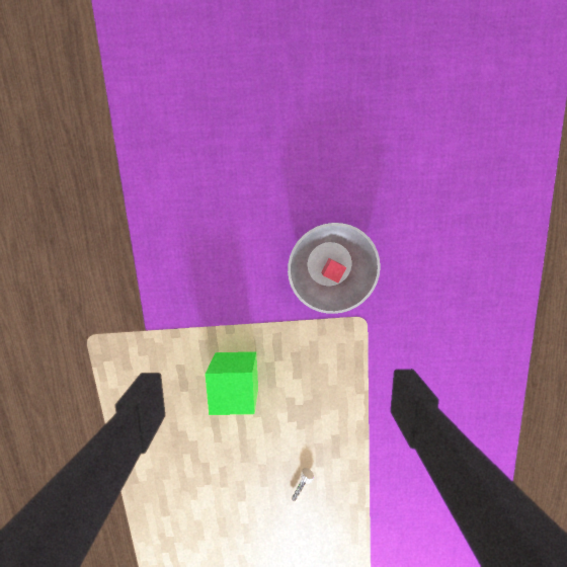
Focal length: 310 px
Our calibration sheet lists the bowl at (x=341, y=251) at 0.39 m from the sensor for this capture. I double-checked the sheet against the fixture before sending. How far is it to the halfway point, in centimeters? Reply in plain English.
That comes to 19.5 cm.
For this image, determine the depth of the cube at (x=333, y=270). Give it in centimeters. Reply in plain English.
Along the camera's viewing axis, the cube at (x=333, y=270) is 37.4 cm out.
